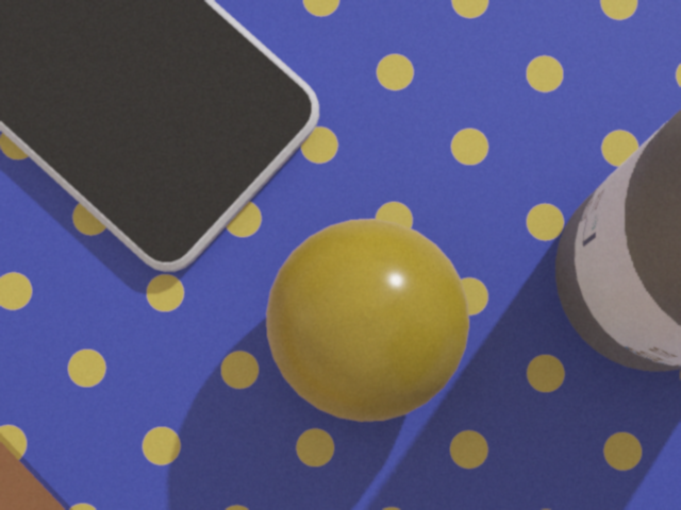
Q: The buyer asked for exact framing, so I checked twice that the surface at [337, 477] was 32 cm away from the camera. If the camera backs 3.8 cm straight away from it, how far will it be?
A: 35.8 cm
